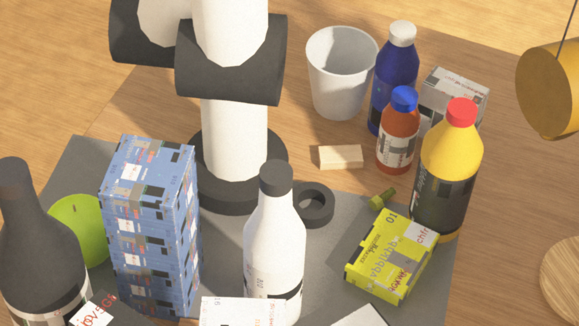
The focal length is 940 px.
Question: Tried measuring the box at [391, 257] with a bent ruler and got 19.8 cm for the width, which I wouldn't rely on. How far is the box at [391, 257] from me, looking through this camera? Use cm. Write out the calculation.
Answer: Real size ≈ 7.2 cm
Edge pixels: (363, 239), (420, 273)
Size in pixels = √((420 - 363)² + (273 - 239)²) = 66 px
Distance from the camera = focal length × real size / size in pixels = 940 × 7.2 / 66 = 102.5 cm
